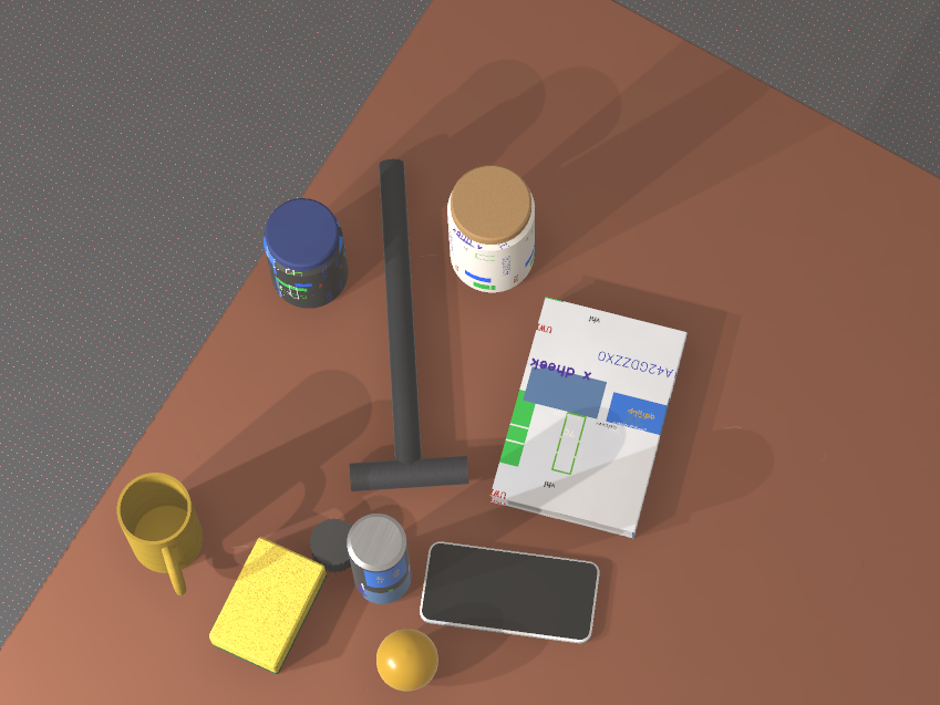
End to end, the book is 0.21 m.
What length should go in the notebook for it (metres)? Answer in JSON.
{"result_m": 0.21}
